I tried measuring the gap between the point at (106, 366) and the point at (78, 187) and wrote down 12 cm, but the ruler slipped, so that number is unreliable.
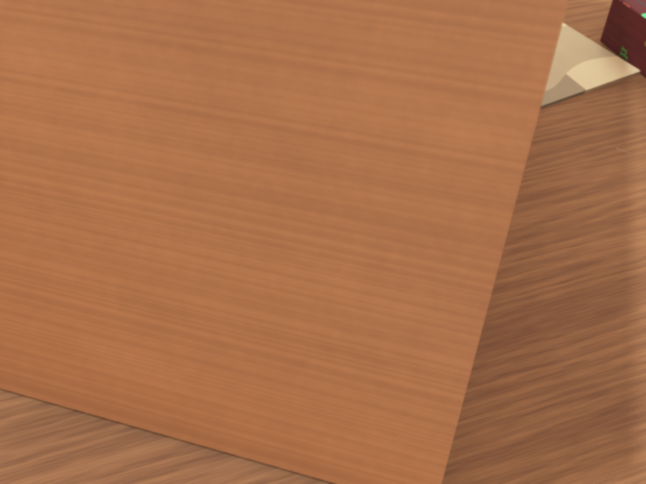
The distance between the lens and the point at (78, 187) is 20.3 cm.
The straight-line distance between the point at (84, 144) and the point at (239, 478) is 16.3 cm.
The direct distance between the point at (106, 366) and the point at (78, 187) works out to 9.6 cm.
